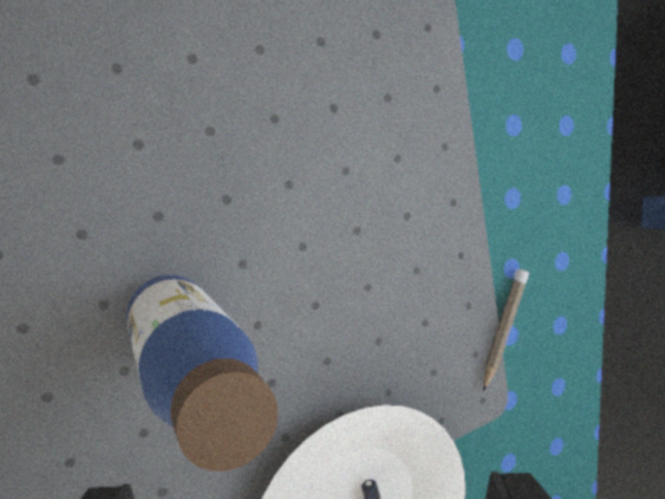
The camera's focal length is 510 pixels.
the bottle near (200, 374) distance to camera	14.9 cm
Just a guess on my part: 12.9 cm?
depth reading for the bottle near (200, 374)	14.9 cm
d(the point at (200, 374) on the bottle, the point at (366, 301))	18.2 cm
